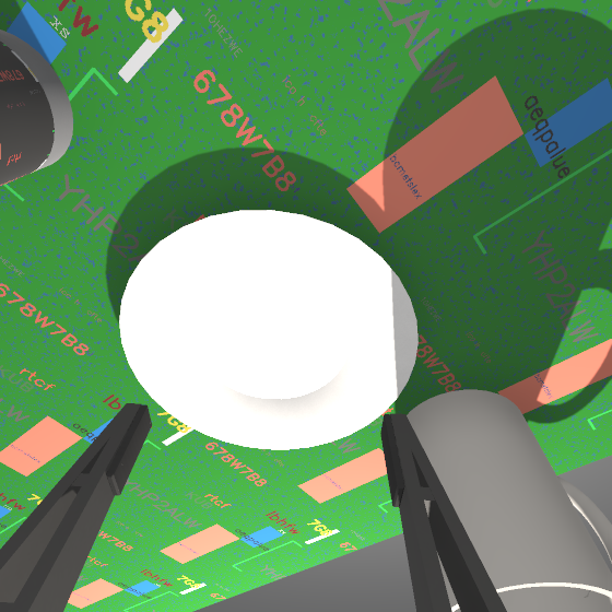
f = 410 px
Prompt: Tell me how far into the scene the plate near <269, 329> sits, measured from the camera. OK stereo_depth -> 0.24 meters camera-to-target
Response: 0.24 meters, as you mentioned.

